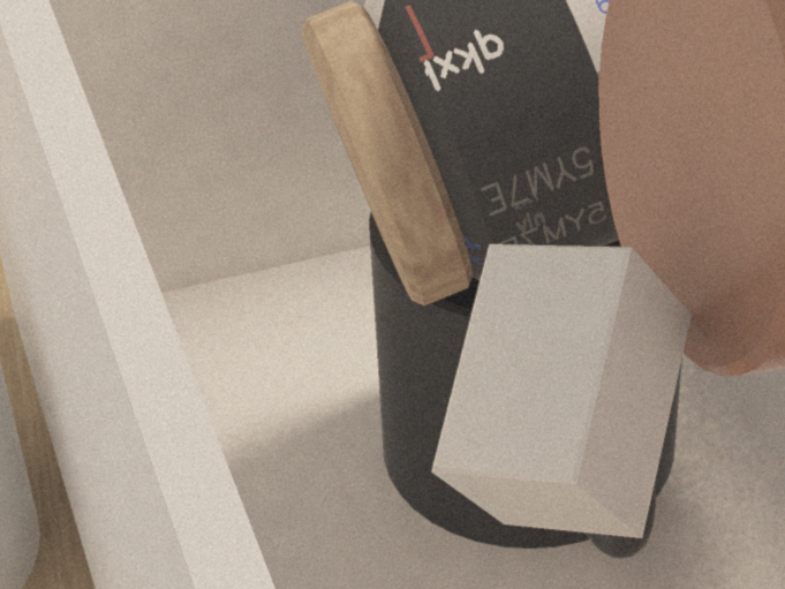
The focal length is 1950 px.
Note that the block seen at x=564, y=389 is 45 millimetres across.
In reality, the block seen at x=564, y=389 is 45 millimetres wide.
